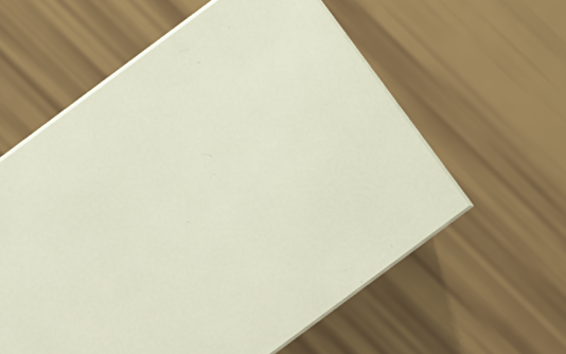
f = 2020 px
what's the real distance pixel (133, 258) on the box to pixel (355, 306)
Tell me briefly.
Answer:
From pixel (133, 258) on the box to pixel (355, 306) it is 11 centimetres.
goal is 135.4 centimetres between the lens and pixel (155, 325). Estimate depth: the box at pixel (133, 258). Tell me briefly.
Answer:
Relative to the camera, the box at pixel (133, 258) sits at a depth of 44.2 centimetres.
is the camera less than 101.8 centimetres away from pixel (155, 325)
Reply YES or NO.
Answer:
YES
